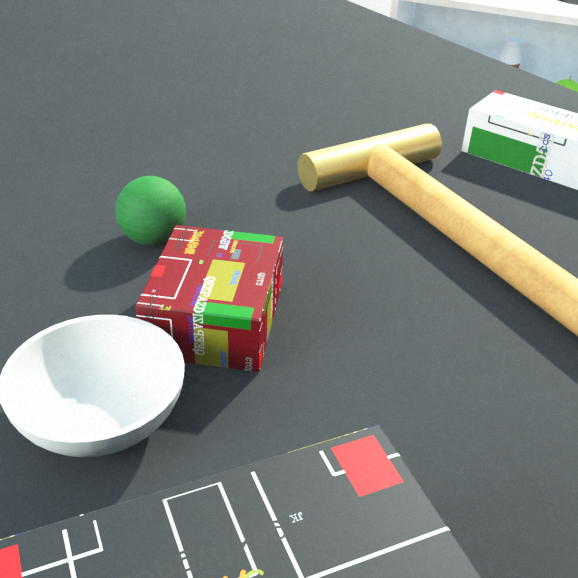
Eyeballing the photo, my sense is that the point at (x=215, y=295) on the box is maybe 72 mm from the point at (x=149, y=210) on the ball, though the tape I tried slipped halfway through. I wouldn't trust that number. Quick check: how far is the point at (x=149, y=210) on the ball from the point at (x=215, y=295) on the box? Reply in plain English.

About 94 mm apart.

